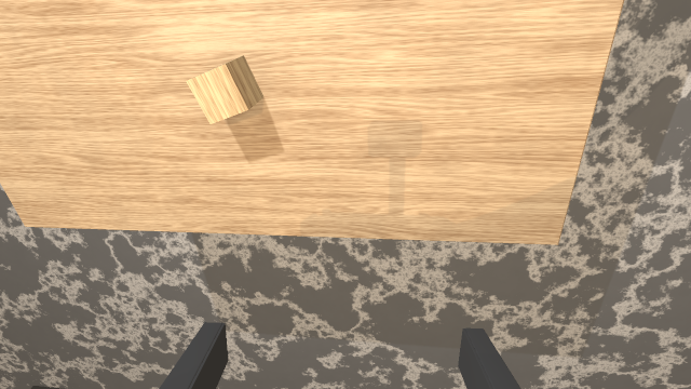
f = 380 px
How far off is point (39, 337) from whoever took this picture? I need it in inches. 70.8 inches.
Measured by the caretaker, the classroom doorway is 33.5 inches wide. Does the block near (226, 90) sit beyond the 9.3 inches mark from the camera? Yep
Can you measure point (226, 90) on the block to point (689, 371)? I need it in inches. Close to 71 inches.
